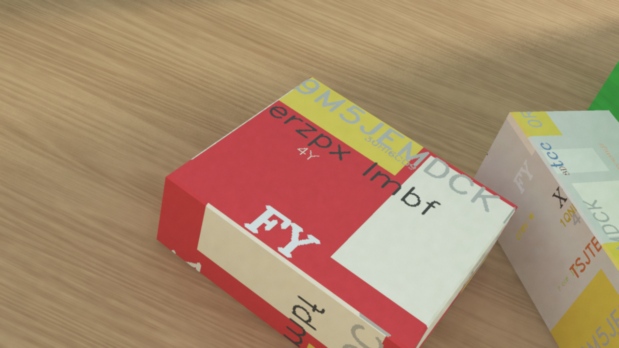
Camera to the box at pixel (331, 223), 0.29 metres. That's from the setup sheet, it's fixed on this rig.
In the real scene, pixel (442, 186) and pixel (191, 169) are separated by 0.107 metres, point to point.
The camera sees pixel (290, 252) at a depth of 0.275 metres.
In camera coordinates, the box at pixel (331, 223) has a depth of 0.29 metres.
